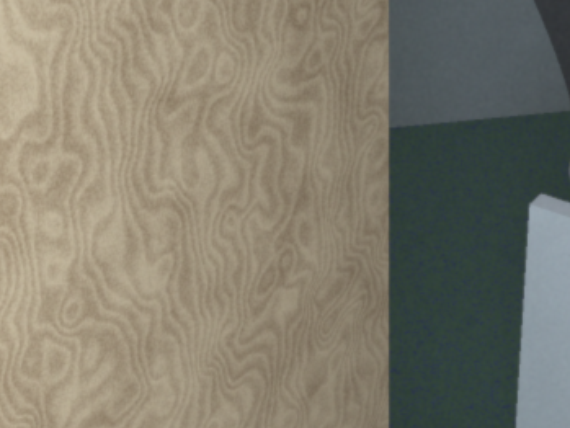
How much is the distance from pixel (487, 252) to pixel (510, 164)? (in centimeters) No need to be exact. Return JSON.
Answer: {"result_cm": 35}
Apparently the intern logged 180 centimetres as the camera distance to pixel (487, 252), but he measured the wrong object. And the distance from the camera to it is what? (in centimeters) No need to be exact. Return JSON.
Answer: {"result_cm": 316}
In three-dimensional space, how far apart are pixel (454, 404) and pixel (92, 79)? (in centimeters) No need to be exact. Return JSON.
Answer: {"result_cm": 206}
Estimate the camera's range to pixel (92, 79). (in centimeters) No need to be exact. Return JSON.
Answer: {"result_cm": 78}
